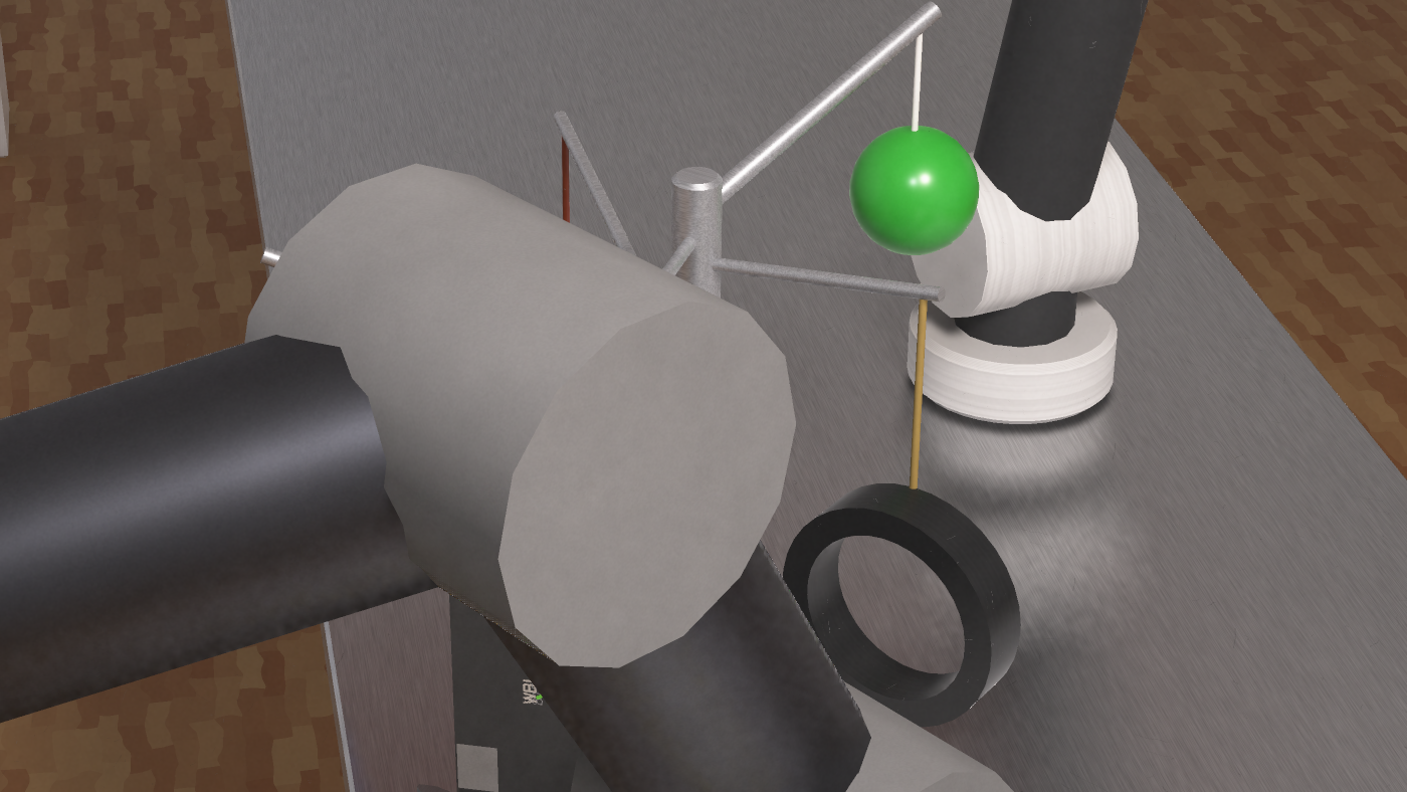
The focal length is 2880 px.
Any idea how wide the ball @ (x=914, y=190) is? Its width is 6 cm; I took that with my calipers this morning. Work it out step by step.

Actual size = 6.0 cm (as stated)
So the width is 6.0 cm.
